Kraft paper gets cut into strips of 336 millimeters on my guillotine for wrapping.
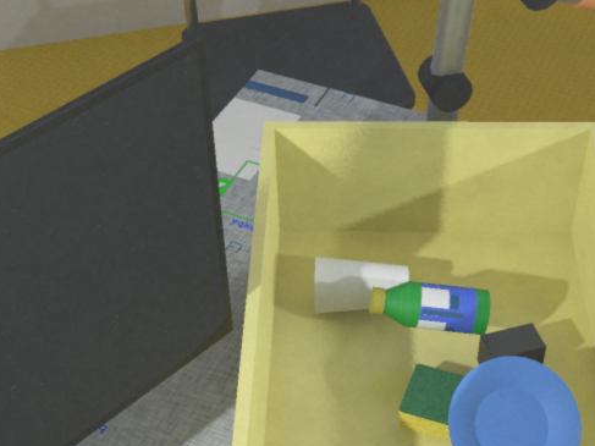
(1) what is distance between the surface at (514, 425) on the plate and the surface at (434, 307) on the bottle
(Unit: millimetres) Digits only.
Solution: 153
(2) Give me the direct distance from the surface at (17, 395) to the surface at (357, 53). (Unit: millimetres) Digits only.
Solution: 1611
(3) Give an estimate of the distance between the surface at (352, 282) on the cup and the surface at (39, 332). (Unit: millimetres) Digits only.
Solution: 461
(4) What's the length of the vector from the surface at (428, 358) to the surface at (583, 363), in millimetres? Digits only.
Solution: 176
